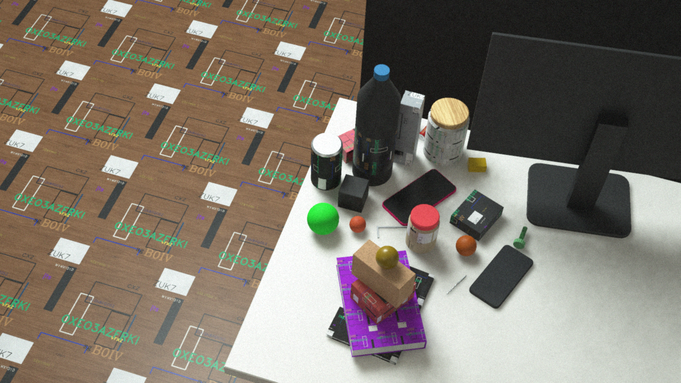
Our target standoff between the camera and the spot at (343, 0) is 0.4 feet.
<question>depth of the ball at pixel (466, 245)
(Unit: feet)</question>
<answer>I'd estimate 6 feet.</answer>
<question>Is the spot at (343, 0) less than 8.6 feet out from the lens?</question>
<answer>No</answer>
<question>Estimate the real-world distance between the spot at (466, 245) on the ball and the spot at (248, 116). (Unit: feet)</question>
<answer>About 5 feet apart.</answer>
